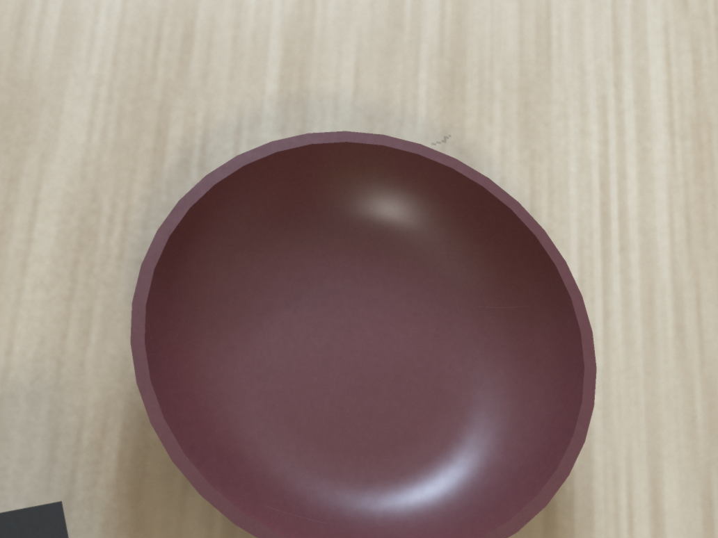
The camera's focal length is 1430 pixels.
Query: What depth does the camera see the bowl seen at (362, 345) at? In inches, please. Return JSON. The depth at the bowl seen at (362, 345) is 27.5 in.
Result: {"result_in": 27.5}
